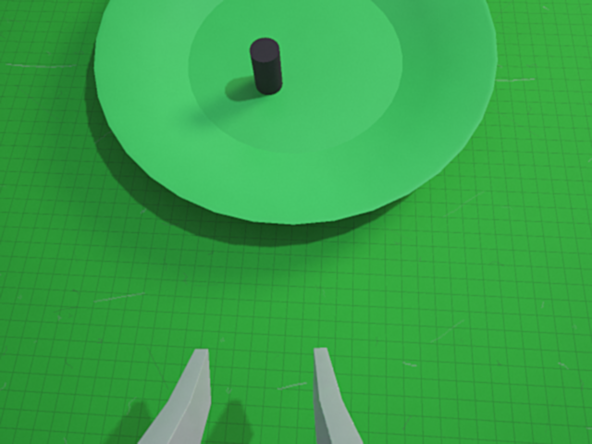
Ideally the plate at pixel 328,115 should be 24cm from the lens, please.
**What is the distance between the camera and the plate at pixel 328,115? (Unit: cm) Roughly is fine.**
26cm.

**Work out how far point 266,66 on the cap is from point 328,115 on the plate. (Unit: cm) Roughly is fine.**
5cm.

